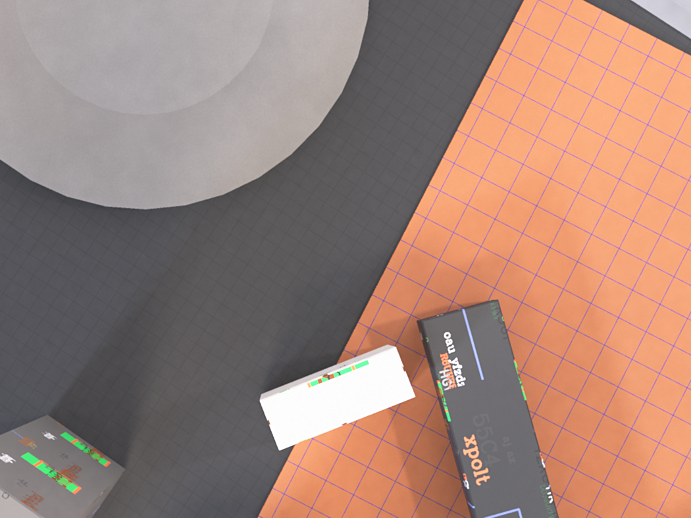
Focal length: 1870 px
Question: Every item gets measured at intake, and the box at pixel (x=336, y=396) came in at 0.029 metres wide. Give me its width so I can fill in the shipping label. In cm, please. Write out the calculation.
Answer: Actual span ≈ 2.9 cm (as stated)
No estimate is needed, so the answer is 2.9 cm.
